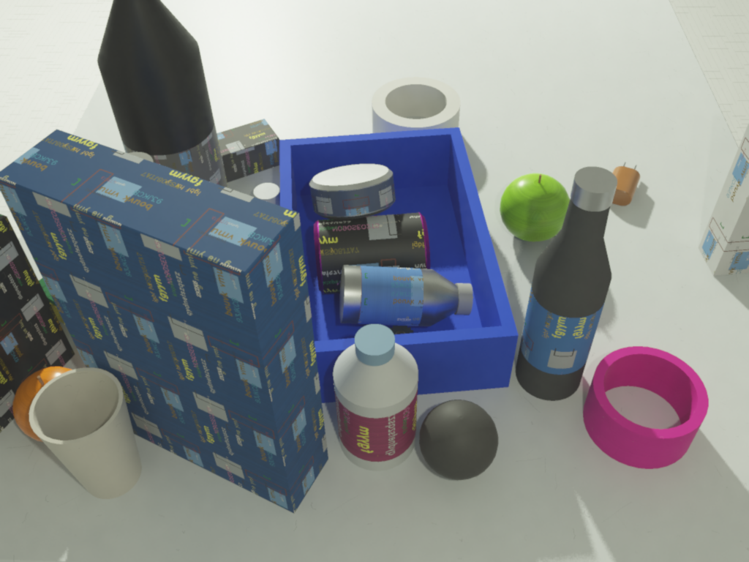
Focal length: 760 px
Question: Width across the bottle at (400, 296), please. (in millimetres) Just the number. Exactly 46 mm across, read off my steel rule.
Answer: 46

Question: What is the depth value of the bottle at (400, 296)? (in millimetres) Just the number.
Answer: 605

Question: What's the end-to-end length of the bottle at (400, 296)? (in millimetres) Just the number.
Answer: 109

